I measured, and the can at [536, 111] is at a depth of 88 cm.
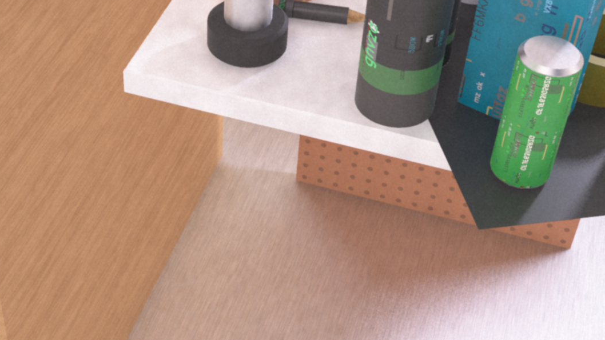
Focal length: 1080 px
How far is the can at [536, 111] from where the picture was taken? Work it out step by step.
Depth ≈ 88.0 cm (your figure)
Answer: 88.0 cm
